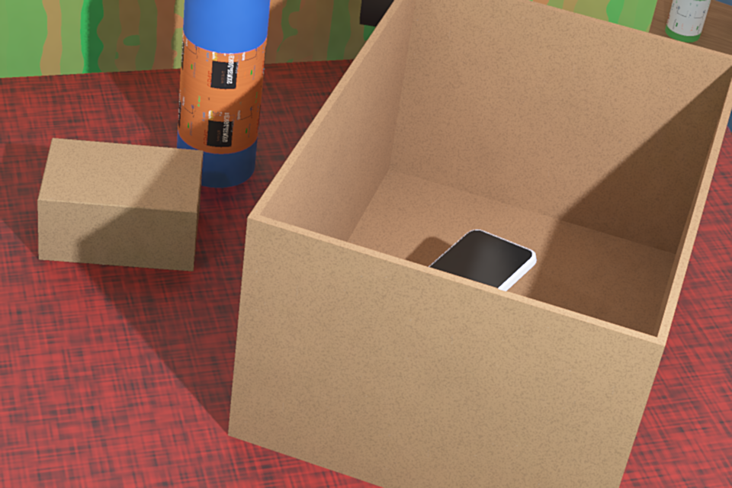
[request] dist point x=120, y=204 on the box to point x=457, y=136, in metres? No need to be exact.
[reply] around 0.34 metres
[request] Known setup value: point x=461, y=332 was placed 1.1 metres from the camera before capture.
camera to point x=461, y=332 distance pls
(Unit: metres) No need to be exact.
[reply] 1.1 metres
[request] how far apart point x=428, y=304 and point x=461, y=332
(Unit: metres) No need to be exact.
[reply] around 0.03 metres
